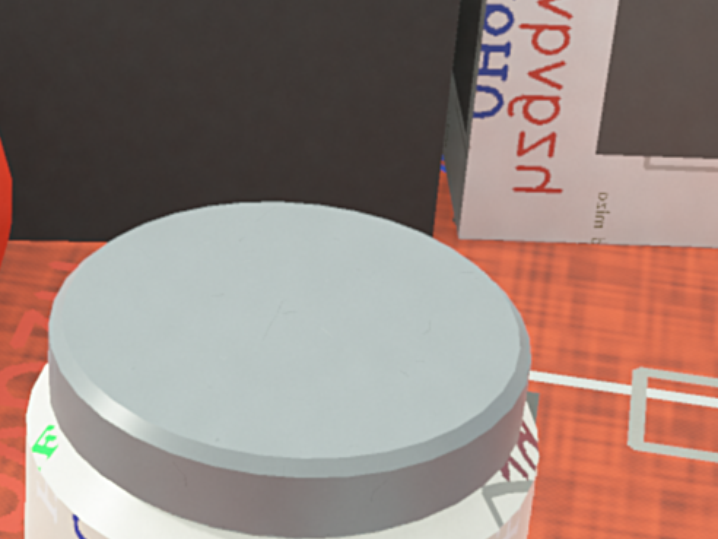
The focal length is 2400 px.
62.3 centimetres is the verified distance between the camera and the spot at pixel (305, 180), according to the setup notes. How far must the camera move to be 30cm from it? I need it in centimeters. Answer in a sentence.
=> That comes to 32.3cm.
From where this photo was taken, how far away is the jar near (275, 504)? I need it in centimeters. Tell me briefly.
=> 38.1cm.
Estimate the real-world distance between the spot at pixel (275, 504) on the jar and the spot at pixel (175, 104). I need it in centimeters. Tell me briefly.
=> Straight line: 24.2cm.
